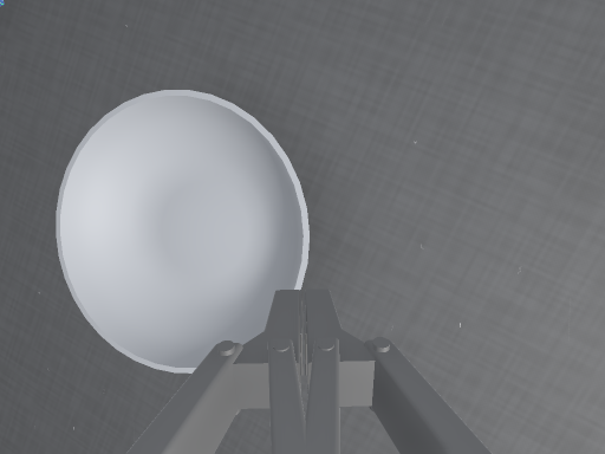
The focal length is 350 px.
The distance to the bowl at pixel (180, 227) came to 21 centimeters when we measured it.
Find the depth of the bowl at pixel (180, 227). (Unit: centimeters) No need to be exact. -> 21
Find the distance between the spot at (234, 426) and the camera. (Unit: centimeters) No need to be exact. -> 21
